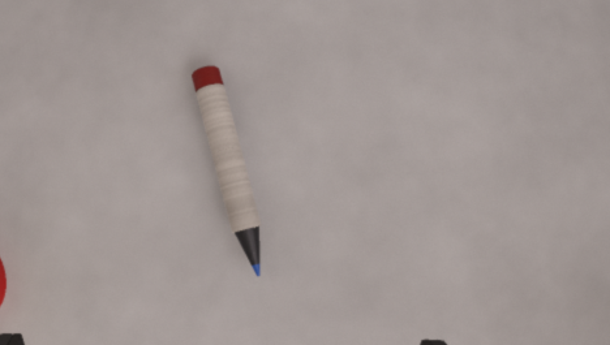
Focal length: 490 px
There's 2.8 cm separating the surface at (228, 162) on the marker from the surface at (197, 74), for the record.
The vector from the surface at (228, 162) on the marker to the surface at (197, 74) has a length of 2.8 cm.
